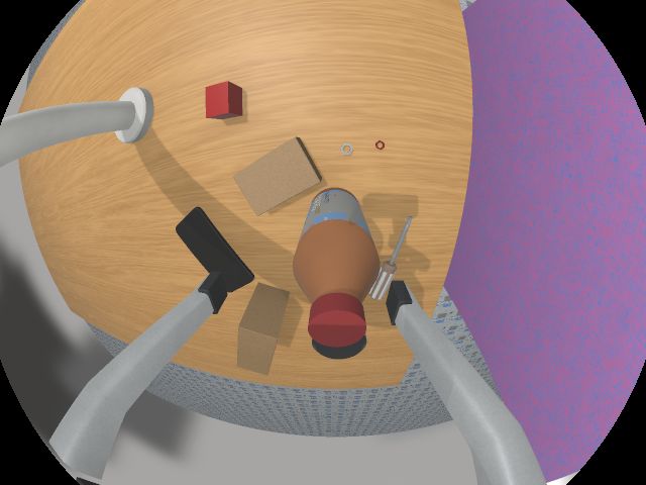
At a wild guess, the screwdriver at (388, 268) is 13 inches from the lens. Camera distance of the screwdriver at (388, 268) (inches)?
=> about 10.9 inches
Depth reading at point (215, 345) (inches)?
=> about 16.6 inches
